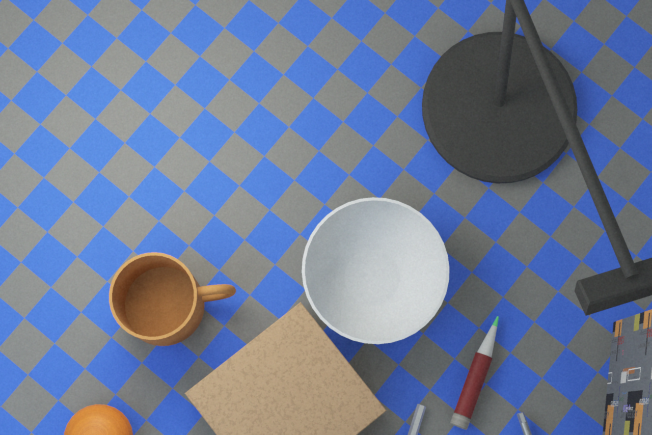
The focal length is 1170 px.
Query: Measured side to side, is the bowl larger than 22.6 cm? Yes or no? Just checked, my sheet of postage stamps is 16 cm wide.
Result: no
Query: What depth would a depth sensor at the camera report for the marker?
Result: 122.2 cm
